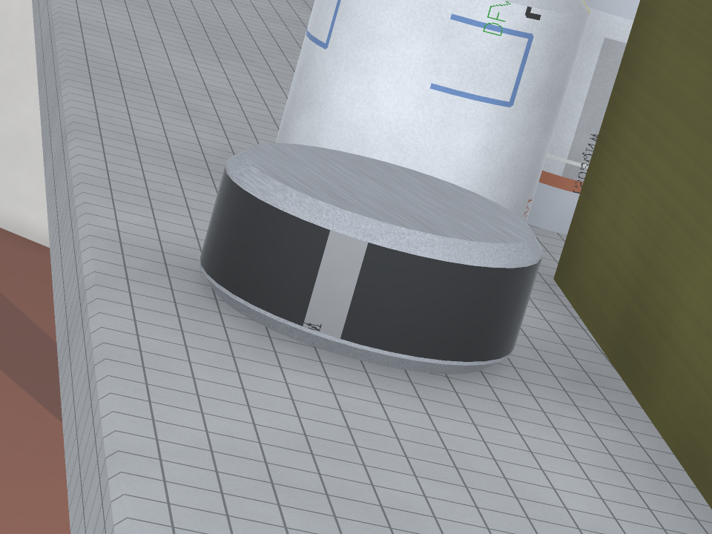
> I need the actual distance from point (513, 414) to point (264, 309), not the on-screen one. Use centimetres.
6.6
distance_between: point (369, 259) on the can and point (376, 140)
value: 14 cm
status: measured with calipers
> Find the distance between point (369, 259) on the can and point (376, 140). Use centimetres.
14
